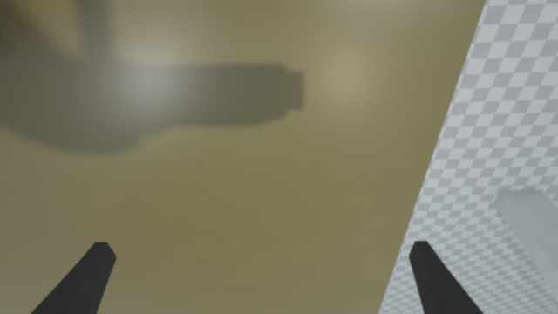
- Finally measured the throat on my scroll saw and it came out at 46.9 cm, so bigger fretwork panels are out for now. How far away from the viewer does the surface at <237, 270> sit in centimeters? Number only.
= 37.3
